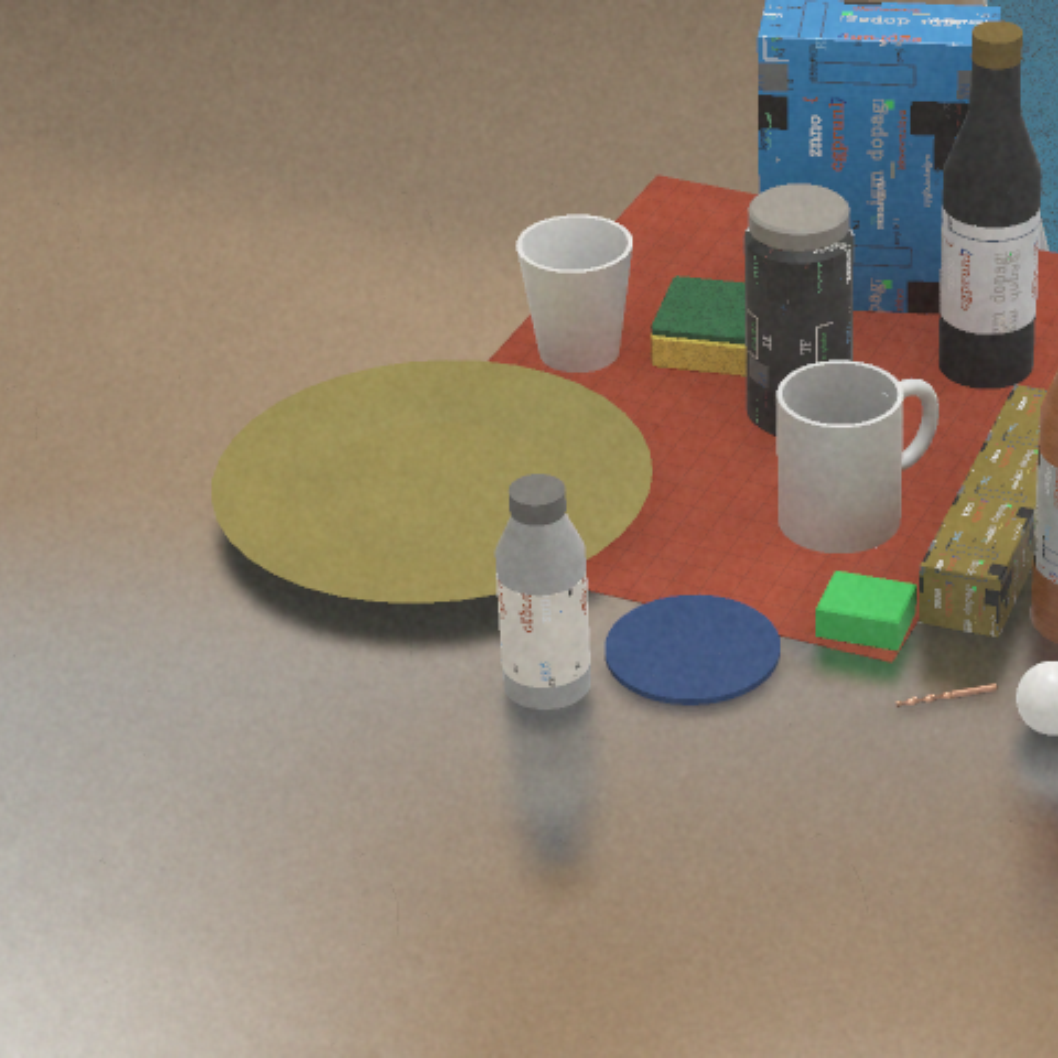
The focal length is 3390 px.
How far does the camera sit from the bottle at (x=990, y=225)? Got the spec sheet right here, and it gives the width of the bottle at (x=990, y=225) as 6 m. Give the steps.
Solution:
6 m can't be right, so I'll go by the picture.
True span ≈ 5.7 cm
Edges: (944, 203), (1039, 207)
Span in pixels = √((1039 - 944)² + (207 - 203)²) = 95 px
Distance from the camera = focal length × true span / span in pixels = 3390 × 5.7 / 95 = 203.4 cm
